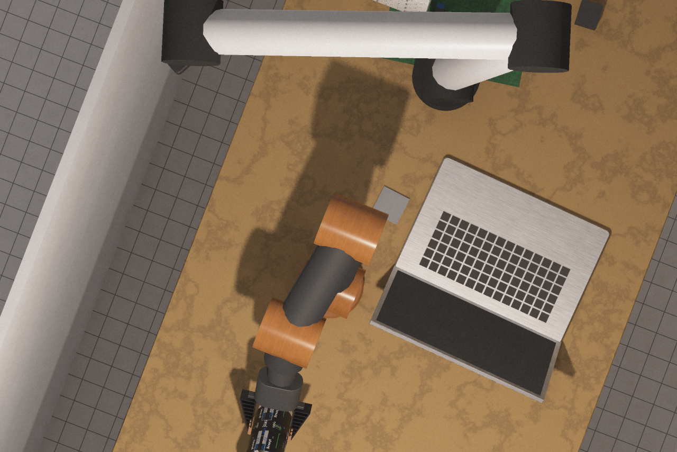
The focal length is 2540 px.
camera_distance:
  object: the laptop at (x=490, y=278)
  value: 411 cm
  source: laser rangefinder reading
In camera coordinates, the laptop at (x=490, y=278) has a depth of 411 cm.
